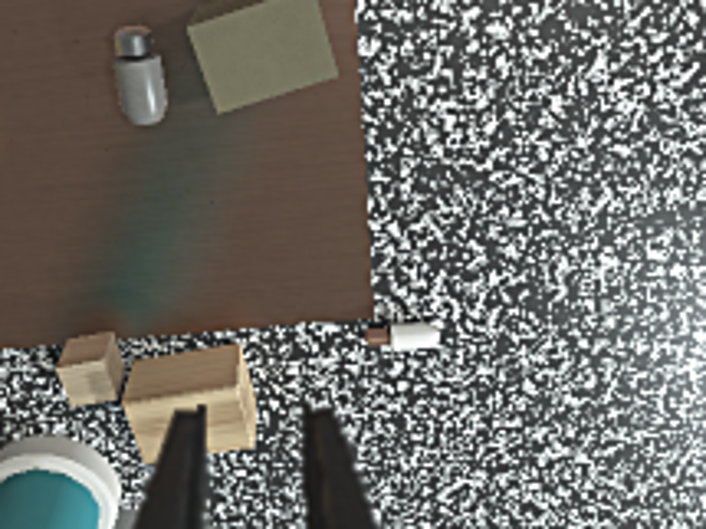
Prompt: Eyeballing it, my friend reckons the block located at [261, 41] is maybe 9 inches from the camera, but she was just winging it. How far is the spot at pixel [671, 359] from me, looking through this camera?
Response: ~19 inches

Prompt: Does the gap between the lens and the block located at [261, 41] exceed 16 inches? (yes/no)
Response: no

